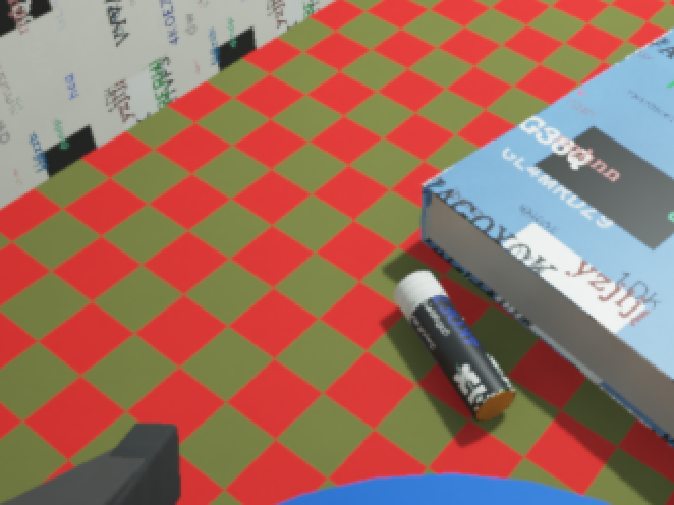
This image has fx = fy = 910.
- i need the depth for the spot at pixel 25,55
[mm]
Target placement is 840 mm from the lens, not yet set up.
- Close to 750 mm.
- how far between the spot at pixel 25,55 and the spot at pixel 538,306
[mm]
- The distance is about 586 mm.
